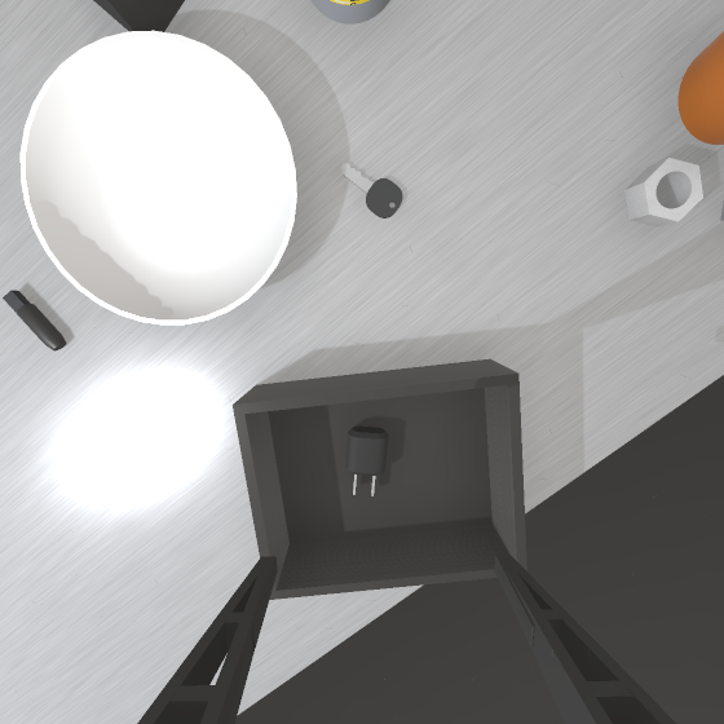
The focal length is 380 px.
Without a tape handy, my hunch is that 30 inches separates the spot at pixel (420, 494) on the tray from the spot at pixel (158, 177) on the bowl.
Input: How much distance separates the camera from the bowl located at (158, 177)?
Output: about 9.2 inches
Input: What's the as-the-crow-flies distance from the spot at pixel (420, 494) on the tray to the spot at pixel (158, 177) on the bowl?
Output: about 10.7 inches
